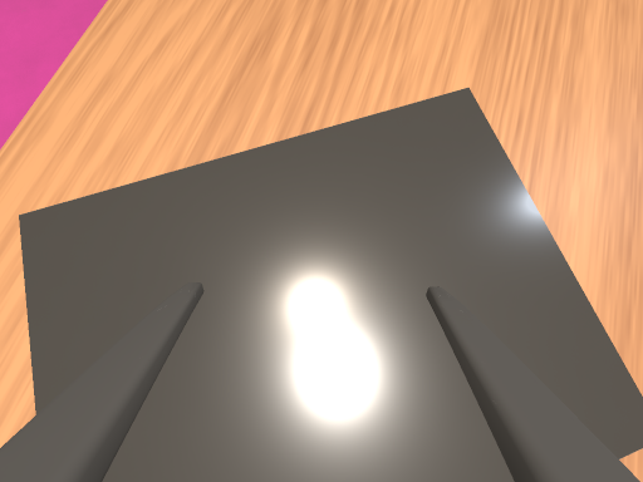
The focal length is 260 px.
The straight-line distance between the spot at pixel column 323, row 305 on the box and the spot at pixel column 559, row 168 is 18 cm.
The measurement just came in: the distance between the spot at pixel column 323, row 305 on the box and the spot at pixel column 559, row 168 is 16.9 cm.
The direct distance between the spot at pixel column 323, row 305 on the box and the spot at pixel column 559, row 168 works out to 16.9 cm.
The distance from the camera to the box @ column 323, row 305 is 10.9 cm.
